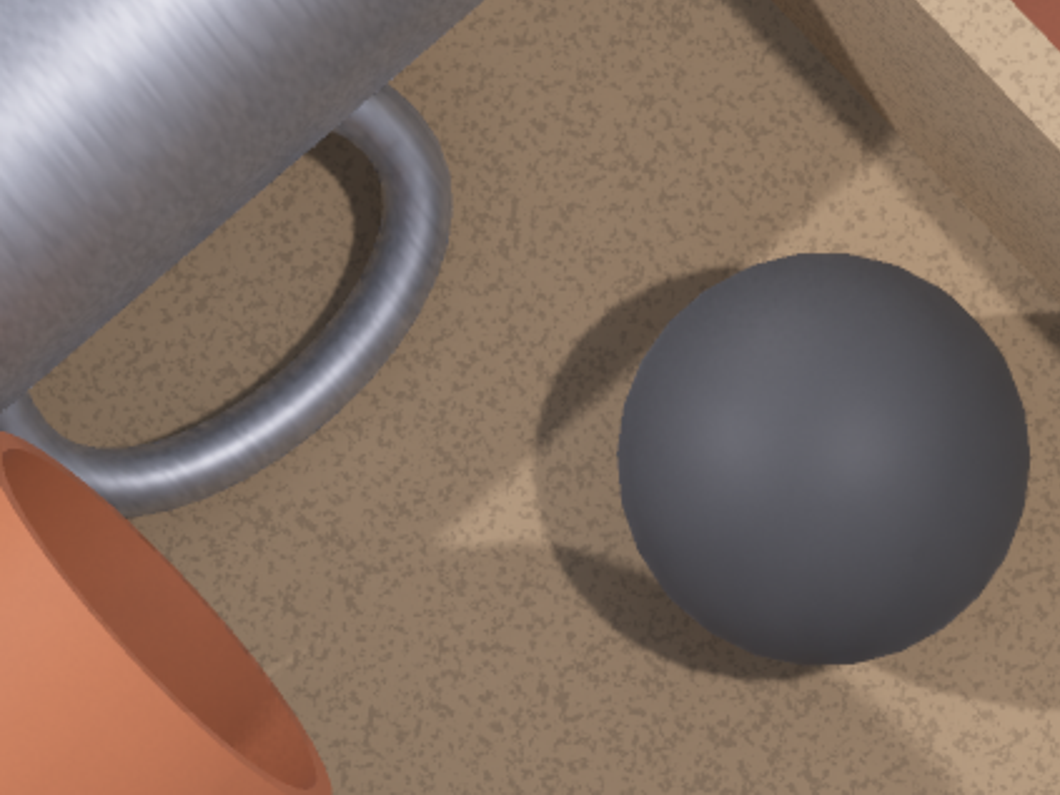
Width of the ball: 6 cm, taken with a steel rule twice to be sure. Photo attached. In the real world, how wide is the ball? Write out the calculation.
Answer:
Physical size = 6.0 cm (your figure)
No estimate is needed, so the answer is 6.0 cm.
